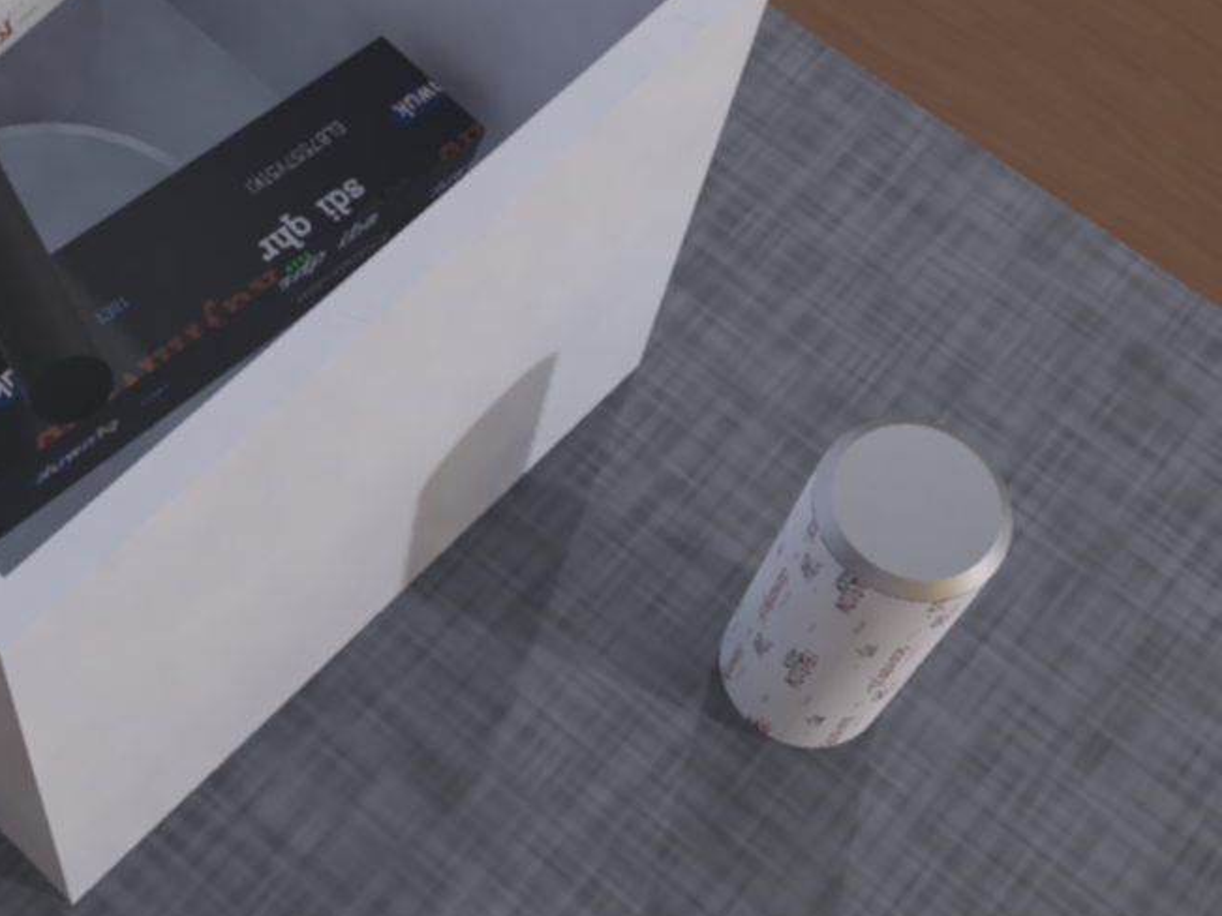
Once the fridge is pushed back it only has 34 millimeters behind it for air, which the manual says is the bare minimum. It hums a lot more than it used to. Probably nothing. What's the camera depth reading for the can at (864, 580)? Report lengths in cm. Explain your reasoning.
True span ≈ 5.0 cm
Endpoints: (781, 530), (939, 636)
Apparent span = √((939 − 781)² + (636 − 530)²) = 190 px
Focal length ≈ 2170 px
Depth = focal length × true span ÷ apparent span = 2170 × 5.0 ÷ 190 = 57.1 cm
